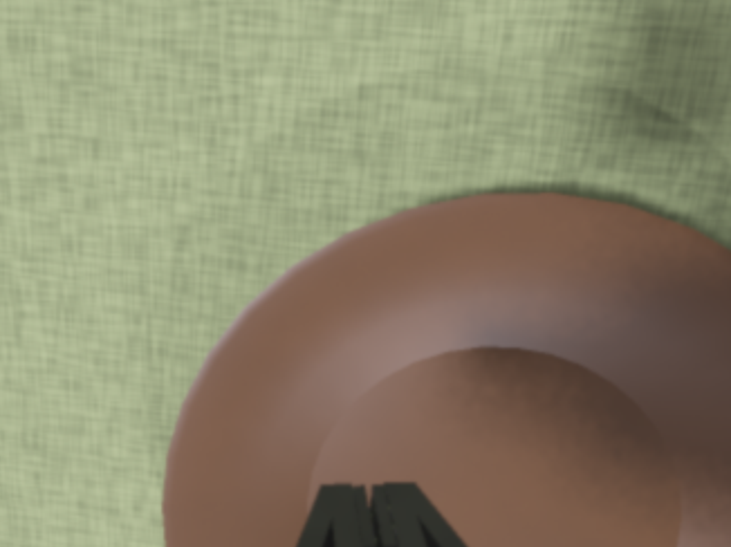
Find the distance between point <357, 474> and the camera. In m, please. 0.184
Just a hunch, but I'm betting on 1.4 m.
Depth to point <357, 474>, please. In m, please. 0.184
